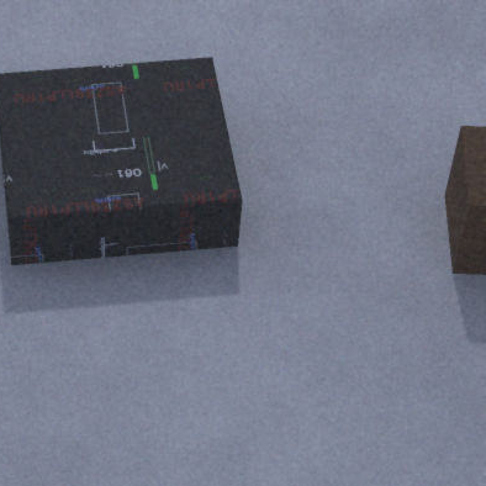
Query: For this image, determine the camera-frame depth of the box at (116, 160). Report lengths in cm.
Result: 62.6 centimeters
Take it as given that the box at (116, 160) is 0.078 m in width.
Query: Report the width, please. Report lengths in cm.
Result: 7.8 centimeters
